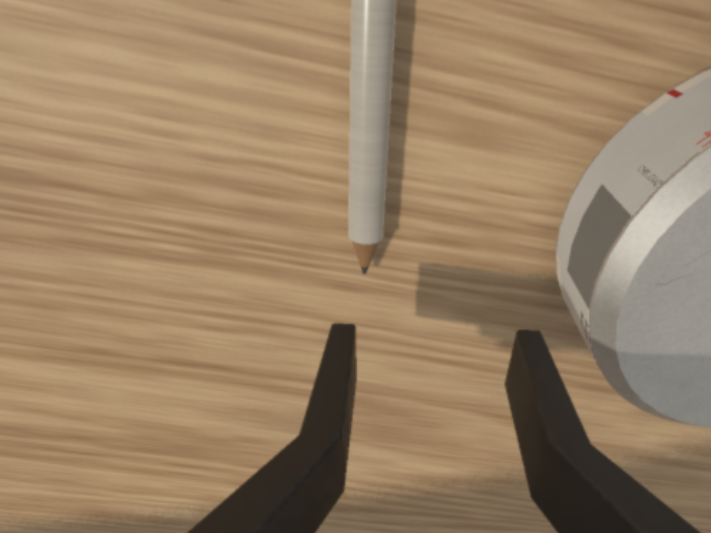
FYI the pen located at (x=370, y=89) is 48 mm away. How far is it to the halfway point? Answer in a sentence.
That would be 24 mm.
